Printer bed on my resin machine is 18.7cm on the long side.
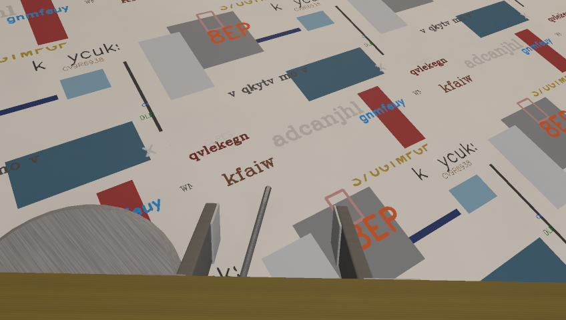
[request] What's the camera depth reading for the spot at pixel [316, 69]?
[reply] Around 28.3cm.
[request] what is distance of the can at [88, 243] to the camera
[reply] Around 15.7cm.
